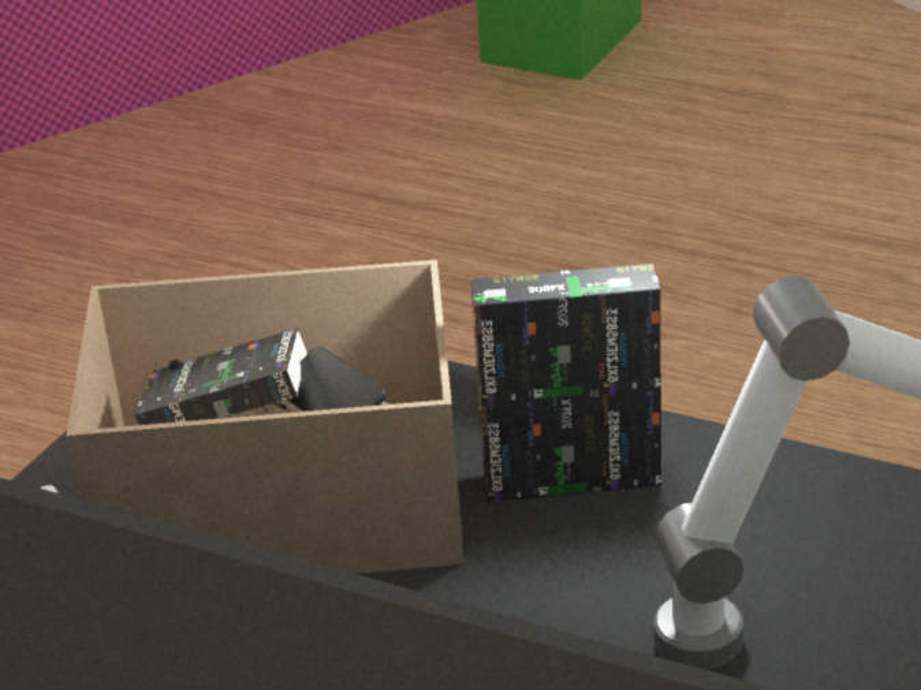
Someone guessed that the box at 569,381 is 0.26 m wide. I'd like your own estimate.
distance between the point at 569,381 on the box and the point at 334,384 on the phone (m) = 0.26
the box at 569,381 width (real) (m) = 0.21
